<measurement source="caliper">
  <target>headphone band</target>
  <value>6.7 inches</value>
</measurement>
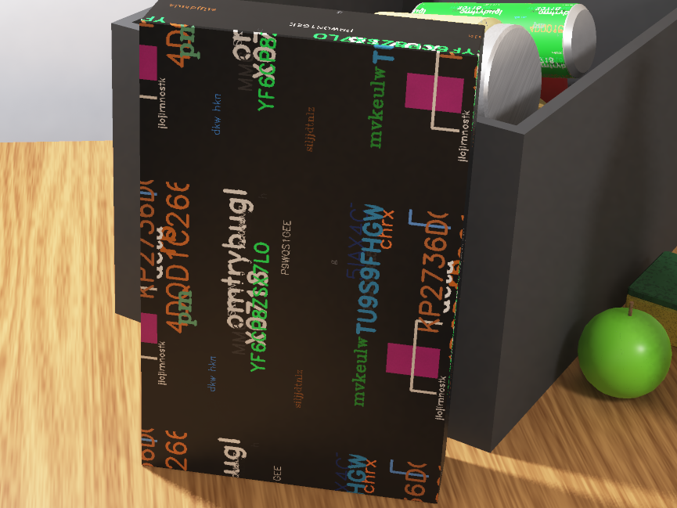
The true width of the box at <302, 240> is 7.2 inches.
